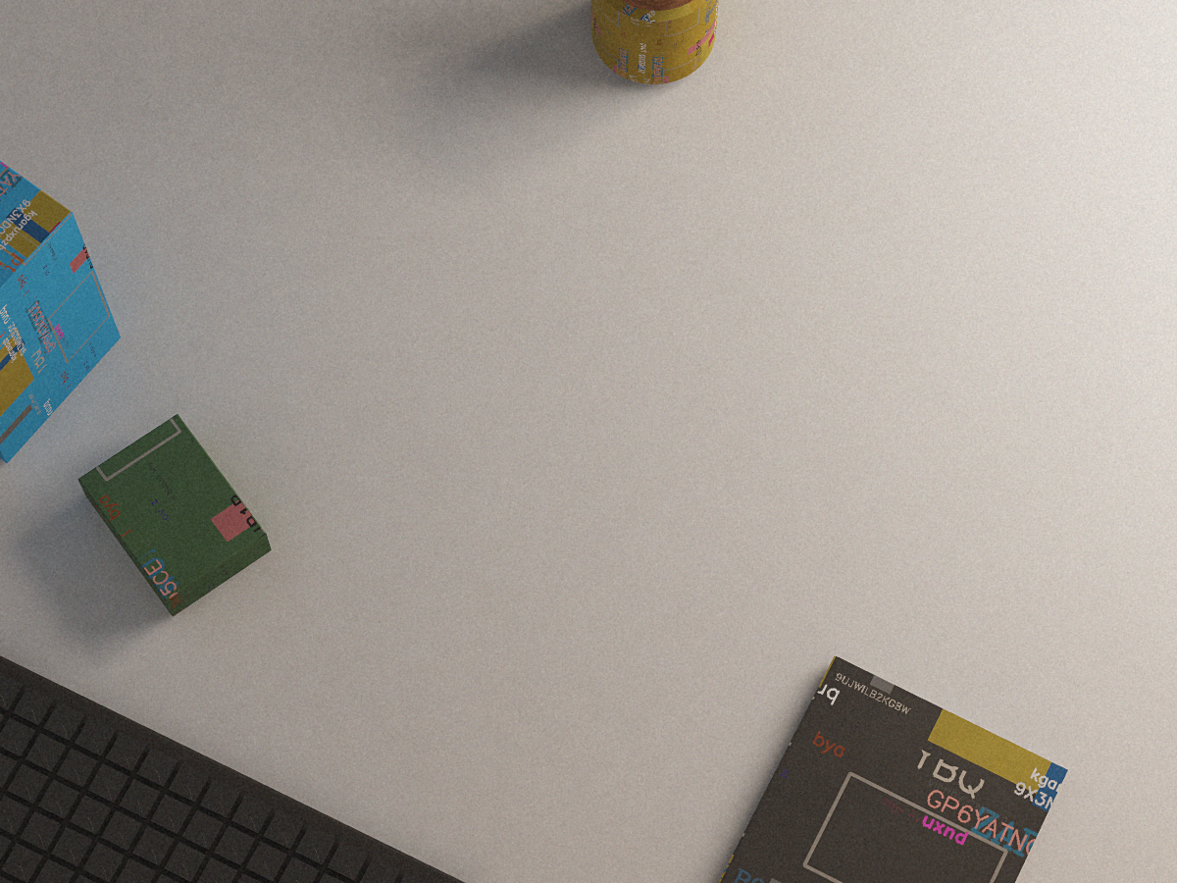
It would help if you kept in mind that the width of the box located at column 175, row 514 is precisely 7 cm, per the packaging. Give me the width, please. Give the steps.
True span = 7.0 cm (as stated)
There's nothing to calculate: the width is 7.0 cm.
